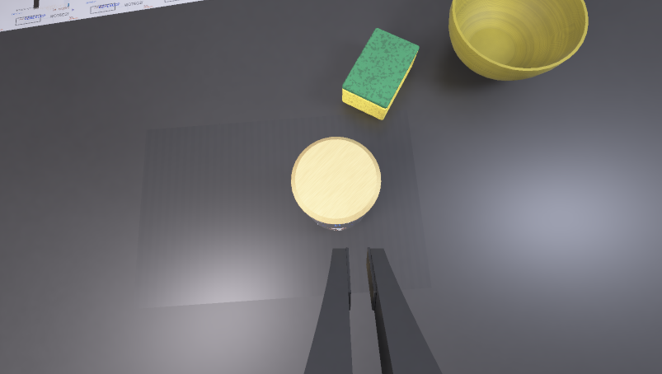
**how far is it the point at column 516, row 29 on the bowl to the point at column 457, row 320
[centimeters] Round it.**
37

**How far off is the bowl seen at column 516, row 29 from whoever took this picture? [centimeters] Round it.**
37

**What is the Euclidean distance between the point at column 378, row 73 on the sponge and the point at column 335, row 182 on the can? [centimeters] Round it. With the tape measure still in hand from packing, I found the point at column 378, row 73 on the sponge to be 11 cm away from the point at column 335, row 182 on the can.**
11

